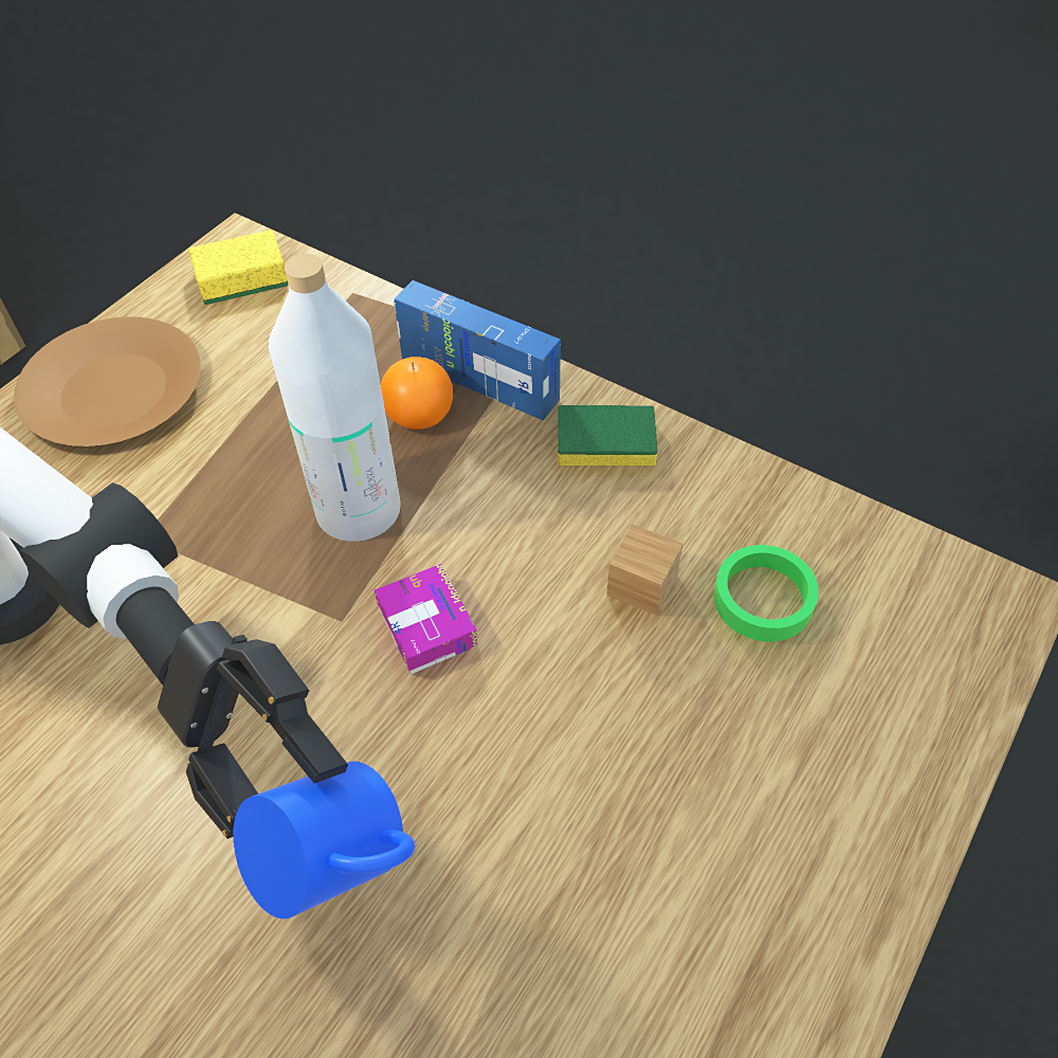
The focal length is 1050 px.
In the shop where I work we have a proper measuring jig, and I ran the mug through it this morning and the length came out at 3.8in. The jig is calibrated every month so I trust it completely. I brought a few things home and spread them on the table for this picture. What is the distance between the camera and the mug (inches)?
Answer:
22.7in
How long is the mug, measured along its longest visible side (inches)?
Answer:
3.8in
